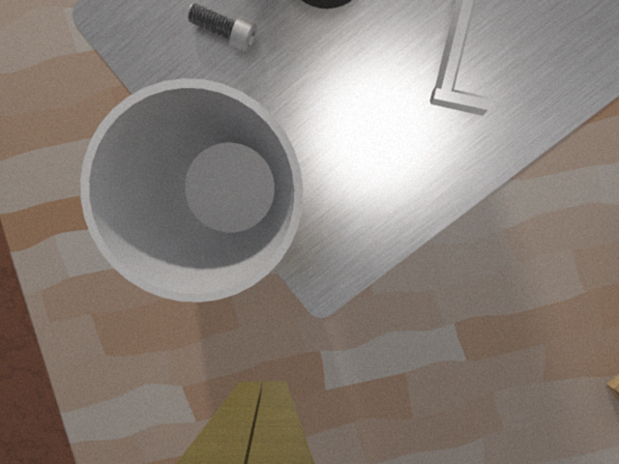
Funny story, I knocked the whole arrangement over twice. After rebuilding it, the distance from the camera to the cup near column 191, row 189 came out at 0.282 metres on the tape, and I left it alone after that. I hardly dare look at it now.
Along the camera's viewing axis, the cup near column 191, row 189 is 0.282 metres out.
